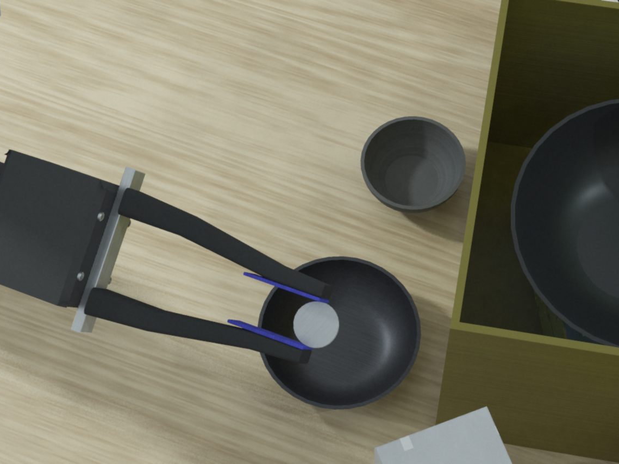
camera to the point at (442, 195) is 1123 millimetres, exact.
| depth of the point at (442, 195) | 1123 millimetres |
